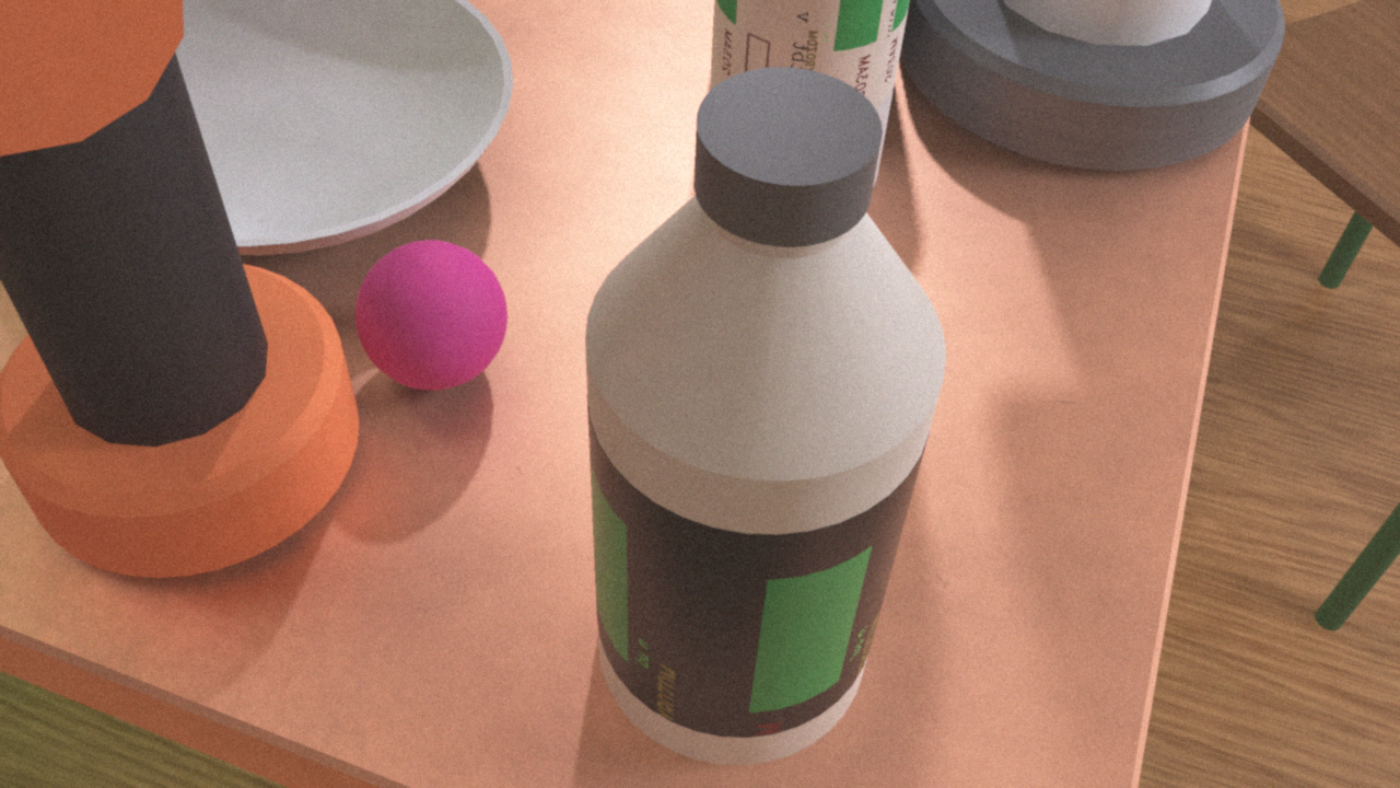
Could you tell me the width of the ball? around 4.2 cm
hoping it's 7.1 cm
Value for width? around 4.2 cm
